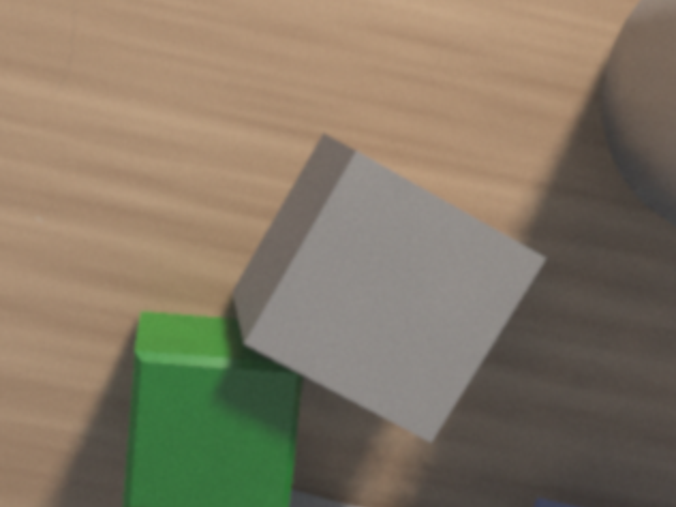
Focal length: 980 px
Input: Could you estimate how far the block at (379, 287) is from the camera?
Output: 0.172 metres.
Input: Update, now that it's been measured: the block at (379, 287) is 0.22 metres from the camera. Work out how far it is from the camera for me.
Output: 0.22 metres.
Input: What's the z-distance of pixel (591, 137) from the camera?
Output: 0.272 metres.
